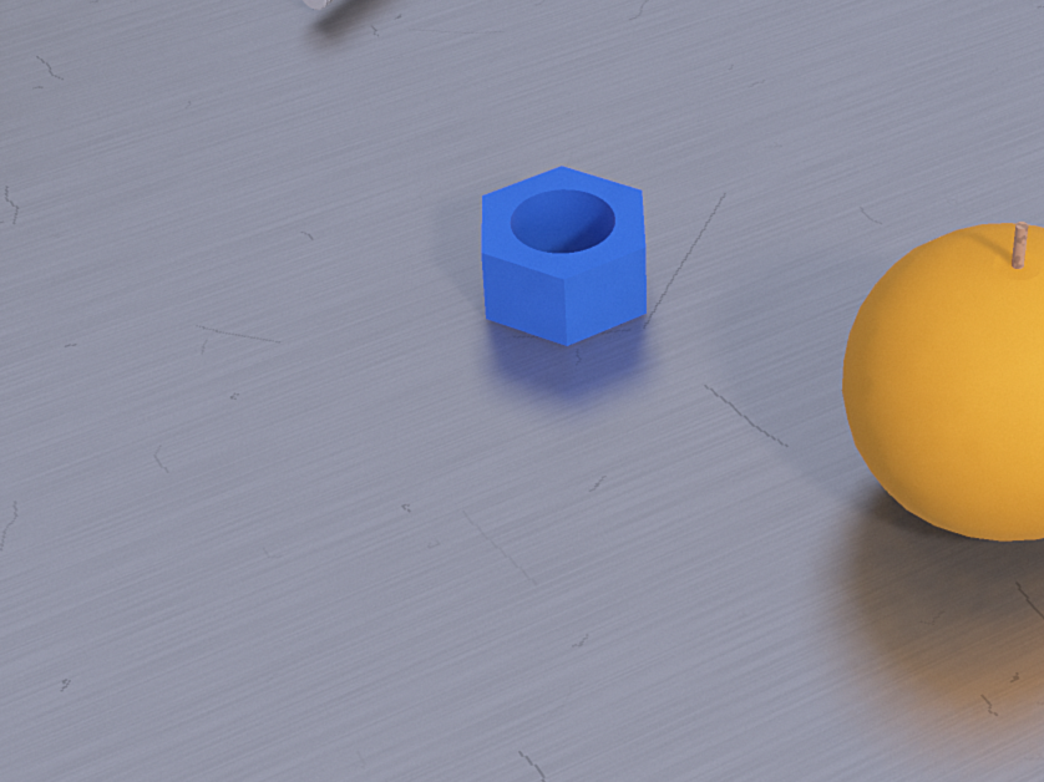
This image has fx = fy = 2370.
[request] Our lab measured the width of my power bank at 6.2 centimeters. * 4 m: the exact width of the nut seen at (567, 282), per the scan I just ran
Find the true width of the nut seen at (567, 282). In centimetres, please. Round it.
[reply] It looks closer to 4 centimeters, so I'd double-check that 4 m.
